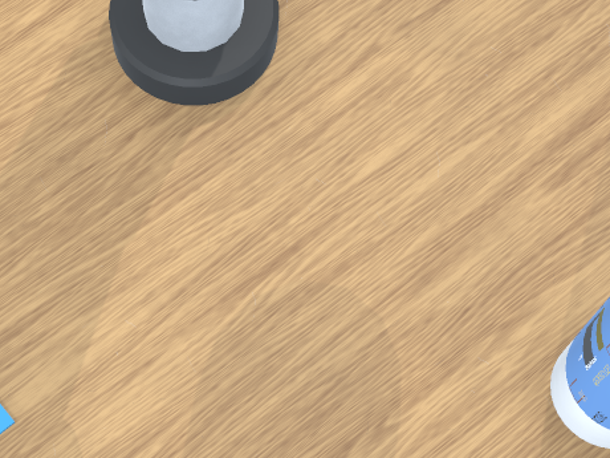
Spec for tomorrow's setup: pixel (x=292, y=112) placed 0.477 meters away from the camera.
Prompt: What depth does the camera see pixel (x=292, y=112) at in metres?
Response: 0.896 meters from the camera.

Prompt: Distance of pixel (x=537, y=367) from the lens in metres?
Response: About 0.836 meters from the camera.

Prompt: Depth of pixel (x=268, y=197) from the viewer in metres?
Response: Around 0.871 meters.

